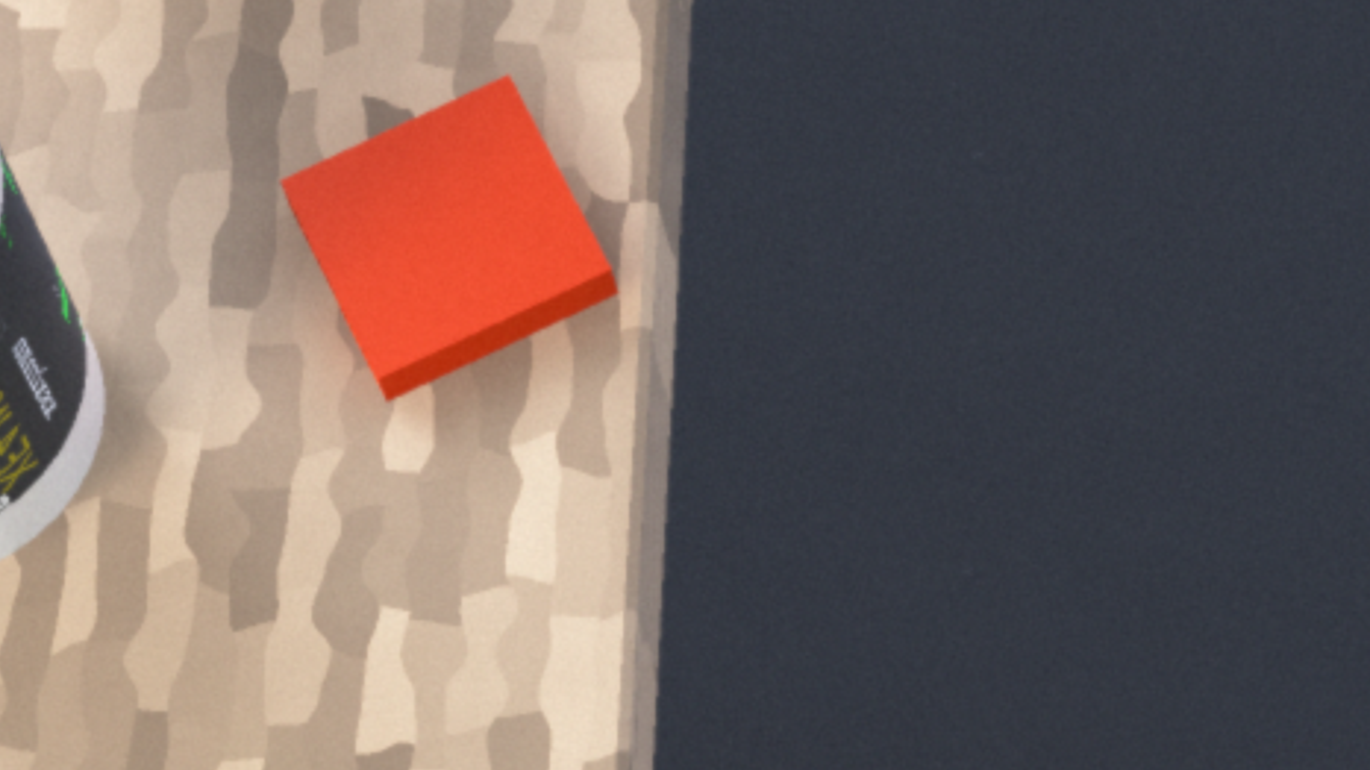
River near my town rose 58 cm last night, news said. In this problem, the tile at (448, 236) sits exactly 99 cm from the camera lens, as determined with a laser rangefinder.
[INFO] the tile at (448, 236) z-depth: 99 cm
